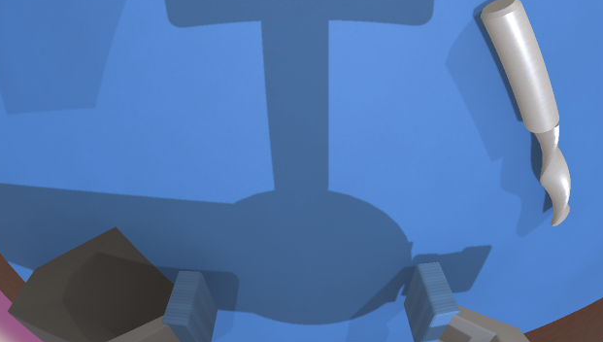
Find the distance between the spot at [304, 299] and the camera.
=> 0.116 m
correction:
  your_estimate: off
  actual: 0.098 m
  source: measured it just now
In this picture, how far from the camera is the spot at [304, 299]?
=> 0.098 m
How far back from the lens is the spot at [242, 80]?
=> 0.06 m
